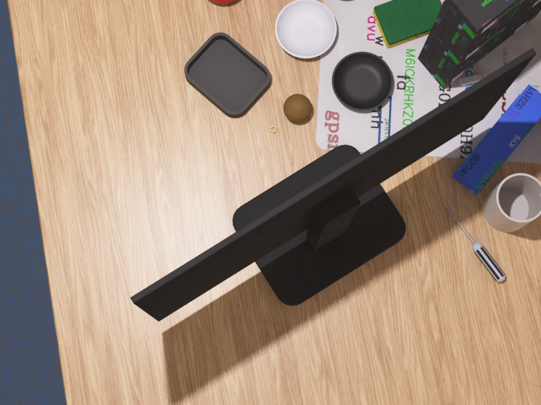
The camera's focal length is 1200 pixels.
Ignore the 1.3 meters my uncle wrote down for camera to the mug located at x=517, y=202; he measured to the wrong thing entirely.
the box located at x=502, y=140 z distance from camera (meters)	1.76
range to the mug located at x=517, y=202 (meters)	1.79
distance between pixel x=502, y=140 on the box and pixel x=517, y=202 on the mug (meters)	0.1
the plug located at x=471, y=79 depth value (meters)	1.81
